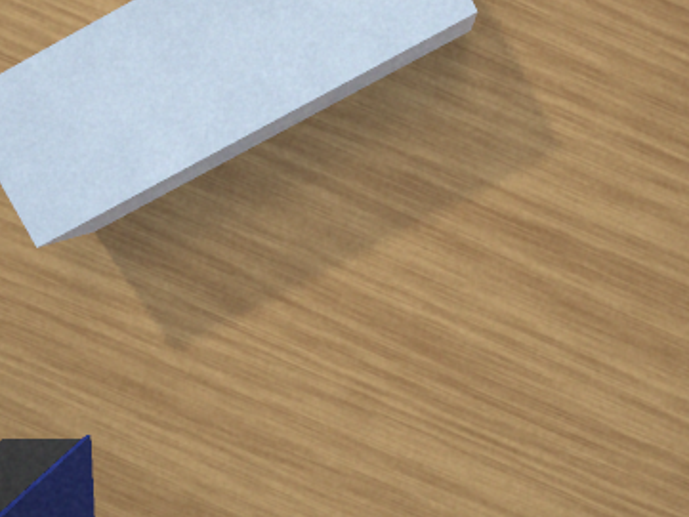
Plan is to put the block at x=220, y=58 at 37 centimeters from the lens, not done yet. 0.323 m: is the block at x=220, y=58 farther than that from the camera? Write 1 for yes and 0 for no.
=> 0
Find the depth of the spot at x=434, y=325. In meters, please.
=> 0.266 m
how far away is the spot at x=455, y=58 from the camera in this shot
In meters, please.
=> 0.251 m
